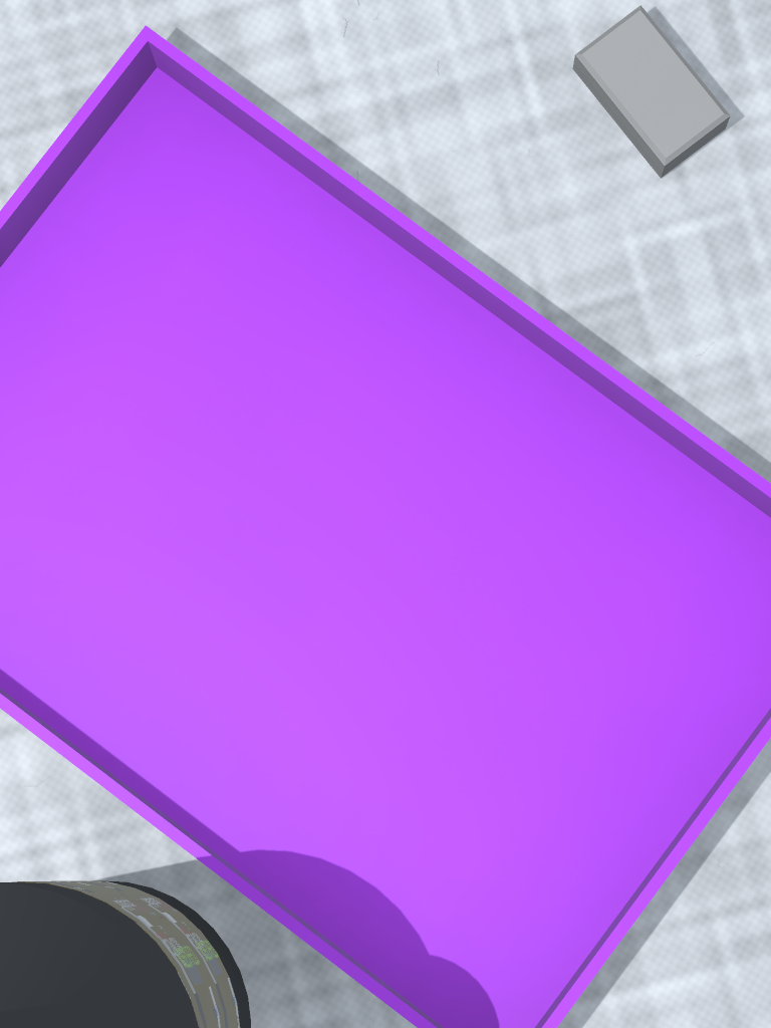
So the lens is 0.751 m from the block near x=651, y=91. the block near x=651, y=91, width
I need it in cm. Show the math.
Depth = 75.1 cm, as given
Endpoints: (615, 120), (687, 62)
Size in pixels = √((687 - 615)² + (120 - 62)²) = 92 px
Focal length ≈ 2820 px
Physical size = depth · size in pixels / focal length = 75.1 · 92 / 2820 = 2.5 cm
